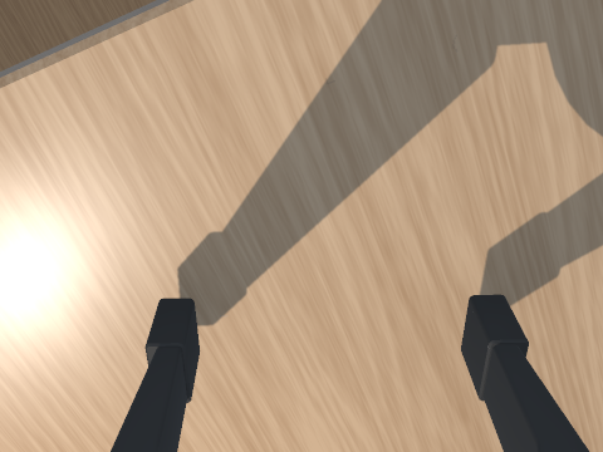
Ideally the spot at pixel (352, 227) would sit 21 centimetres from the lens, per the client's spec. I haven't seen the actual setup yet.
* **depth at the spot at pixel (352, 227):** 16.1 centimetres.
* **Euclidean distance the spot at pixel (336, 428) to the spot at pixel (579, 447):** 8.9 centimetres.
